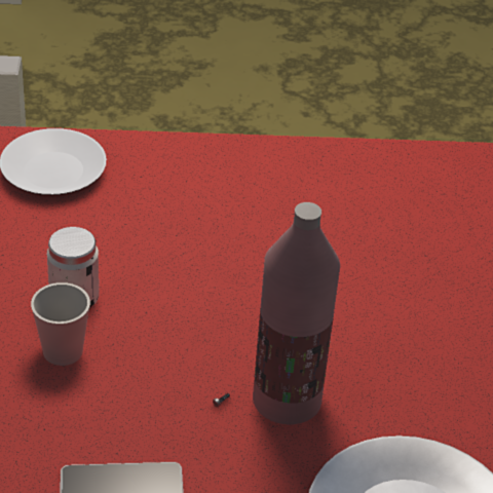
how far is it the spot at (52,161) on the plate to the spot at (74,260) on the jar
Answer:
1.1 feet.
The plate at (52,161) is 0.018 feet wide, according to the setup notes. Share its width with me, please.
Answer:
About 0.5 feet, going by the photo. Is 0.018 feet a typo?
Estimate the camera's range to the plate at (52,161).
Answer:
6.8 feet.
